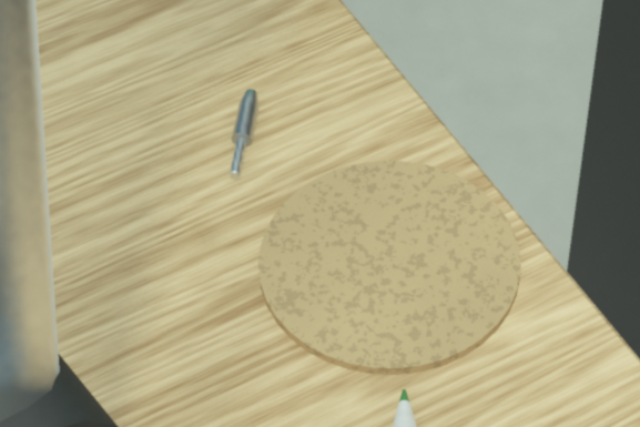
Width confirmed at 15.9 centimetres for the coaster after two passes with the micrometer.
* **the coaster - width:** 15.9 centimetres.
